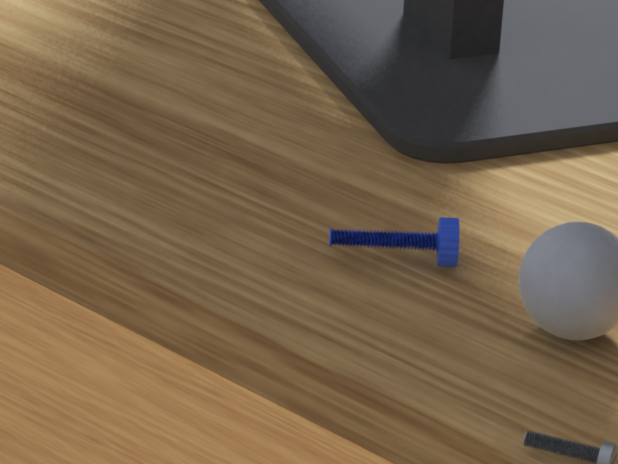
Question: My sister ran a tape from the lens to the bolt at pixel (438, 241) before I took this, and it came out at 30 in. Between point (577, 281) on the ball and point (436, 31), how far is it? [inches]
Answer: 8.5 in.

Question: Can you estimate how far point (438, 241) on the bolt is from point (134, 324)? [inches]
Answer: 4 in.

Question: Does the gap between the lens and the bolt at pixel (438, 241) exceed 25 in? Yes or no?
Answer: Yes.

